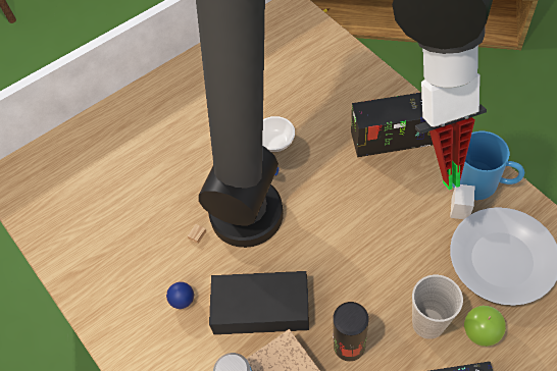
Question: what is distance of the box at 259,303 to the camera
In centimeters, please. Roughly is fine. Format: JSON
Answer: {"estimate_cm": 106}

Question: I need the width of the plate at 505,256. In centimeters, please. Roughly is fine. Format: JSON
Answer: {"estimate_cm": 19}

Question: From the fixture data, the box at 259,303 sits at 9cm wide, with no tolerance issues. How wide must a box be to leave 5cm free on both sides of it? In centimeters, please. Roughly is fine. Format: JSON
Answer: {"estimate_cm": 19}

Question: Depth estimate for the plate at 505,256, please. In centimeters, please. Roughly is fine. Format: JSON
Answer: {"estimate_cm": 107}

